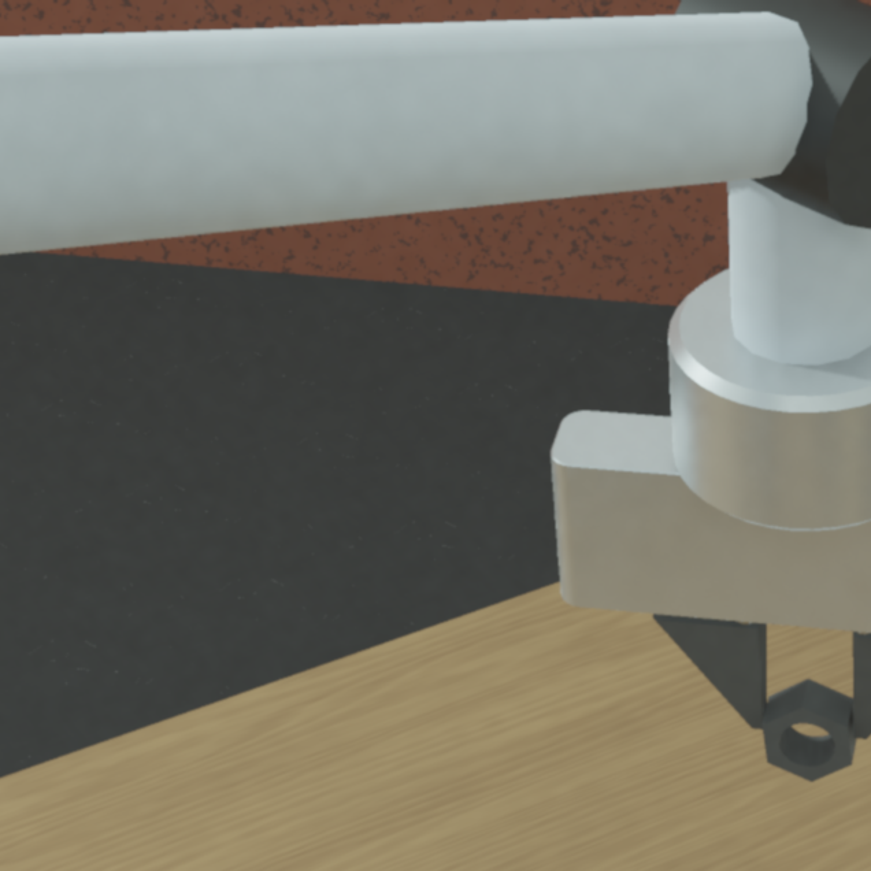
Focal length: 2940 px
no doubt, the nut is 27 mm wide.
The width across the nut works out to 27 mm.
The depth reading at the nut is 873 mm.
